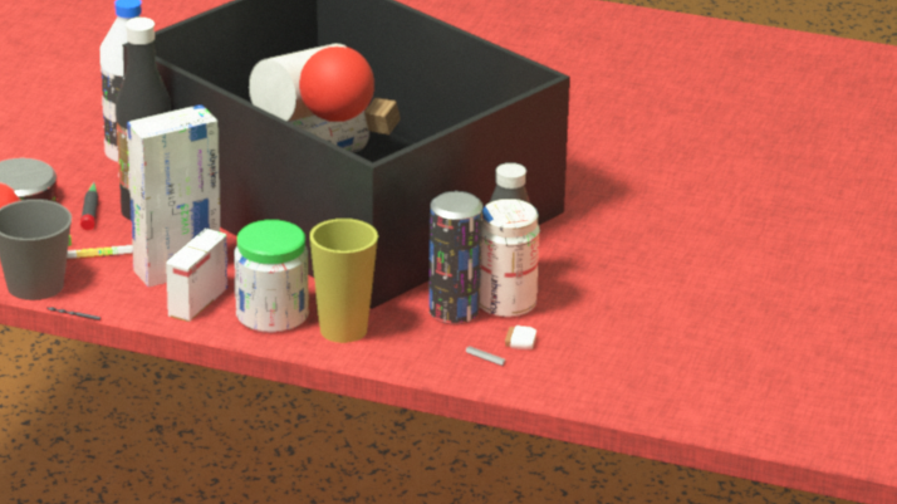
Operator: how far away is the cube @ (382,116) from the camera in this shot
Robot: The cube @ (382,116) sits about 3.25 metres away.
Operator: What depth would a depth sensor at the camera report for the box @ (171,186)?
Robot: It's about 3.02 metres away.
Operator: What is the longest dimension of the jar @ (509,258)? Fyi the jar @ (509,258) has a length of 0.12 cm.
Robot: I think there's been a mix-up: it looks like 0.12 metres, not 0.12 cm.
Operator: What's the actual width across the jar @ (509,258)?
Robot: Around 0.06 metres, I'd say.
